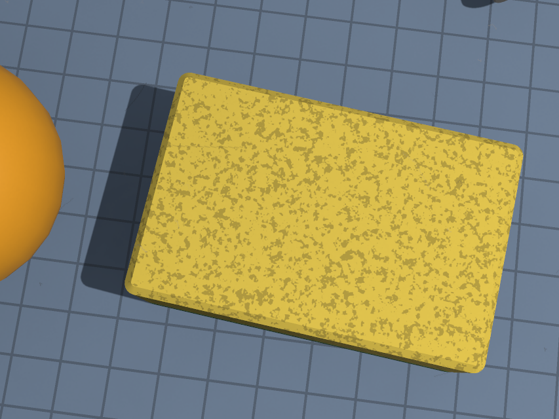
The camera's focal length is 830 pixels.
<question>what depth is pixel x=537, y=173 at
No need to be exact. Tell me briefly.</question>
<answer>It's 26 centimetres away.</answer>
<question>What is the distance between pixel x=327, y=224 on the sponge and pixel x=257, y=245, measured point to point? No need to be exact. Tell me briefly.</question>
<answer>Straight line: 2 centimetres.</answer>
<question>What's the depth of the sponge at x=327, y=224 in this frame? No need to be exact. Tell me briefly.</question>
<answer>Estimated at 22 centimetres.</answer>
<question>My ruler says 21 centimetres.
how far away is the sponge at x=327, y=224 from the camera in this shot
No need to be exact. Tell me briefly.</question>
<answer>From what you told me, 21 centimetres.</answer>
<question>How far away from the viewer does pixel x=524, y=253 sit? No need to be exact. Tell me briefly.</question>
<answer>It's 24 centimetres away.</answer>
